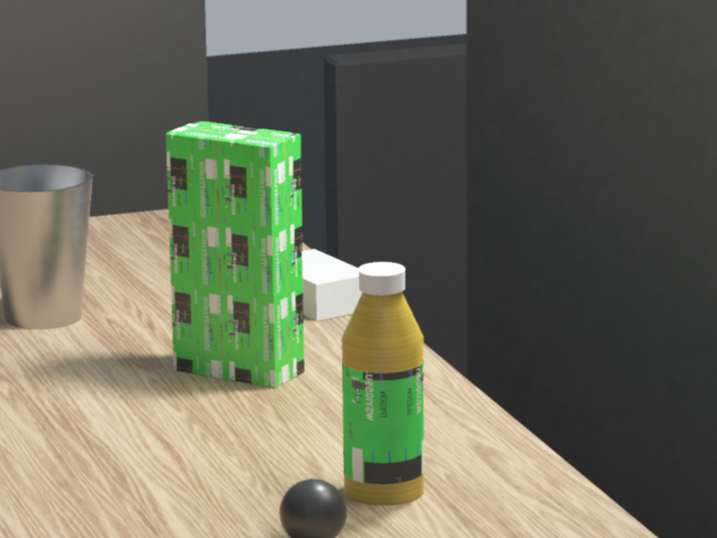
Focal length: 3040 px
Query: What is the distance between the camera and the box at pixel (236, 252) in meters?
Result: 2.21
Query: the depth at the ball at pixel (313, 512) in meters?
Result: 1.9
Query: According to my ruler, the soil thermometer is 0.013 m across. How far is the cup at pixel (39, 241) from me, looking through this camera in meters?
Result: 2.33
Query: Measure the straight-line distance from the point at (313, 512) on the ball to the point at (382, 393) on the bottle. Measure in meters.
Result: 0.11
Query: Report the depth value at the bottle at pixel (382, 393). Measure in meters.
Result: 1.97
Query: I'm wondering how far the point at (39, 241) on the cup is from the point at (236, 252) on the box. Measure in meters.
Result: 0.2
